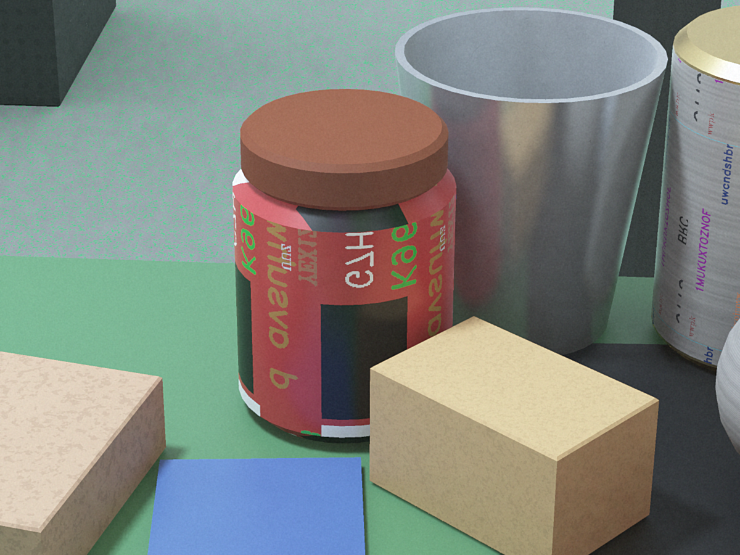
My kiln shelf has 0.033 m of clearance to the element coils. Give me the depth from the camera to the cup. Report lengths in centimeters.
60.7
